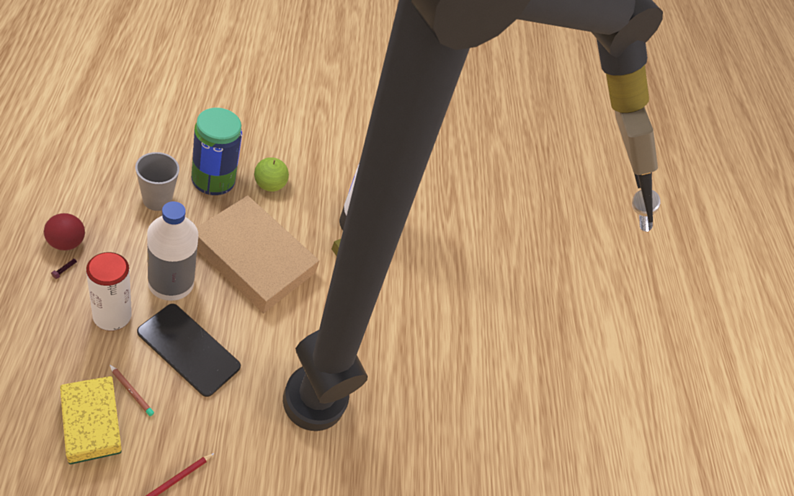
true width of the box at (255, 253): 5 inches.
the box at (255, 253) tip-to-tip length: 7 inches.
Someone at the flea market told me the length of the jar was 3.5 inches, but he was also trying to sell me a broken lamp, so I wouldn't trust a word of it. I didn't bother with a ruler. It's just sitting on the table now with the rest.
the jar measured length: 6 inches.
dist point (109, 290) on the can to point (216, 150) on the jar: 11.6 inches.
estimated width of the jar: 2.8 inches.
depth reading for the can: 35.7 inches.
